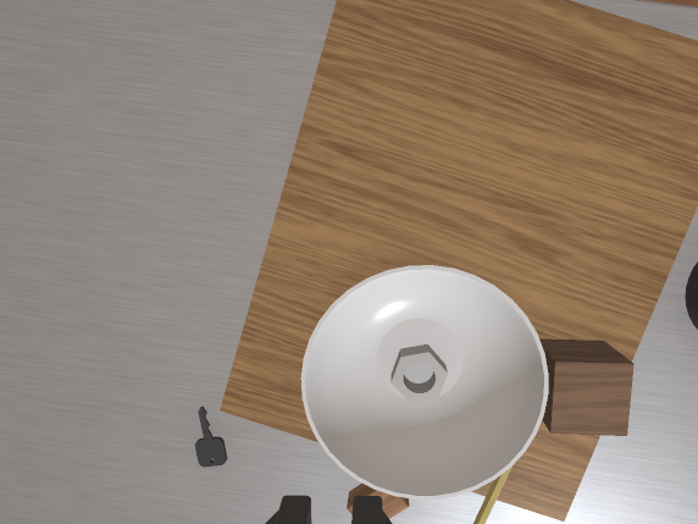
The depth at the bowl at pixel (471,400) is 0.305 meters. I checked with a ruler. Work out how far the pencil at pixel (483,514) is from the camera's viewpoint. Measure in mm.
Around 316 mm

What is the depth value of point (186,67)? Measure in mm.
Around 297 mm

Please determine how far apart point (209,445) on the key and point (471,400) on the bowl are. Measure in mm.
Around 161 mm

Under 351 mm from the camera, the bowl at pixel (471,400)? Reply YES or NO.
YES

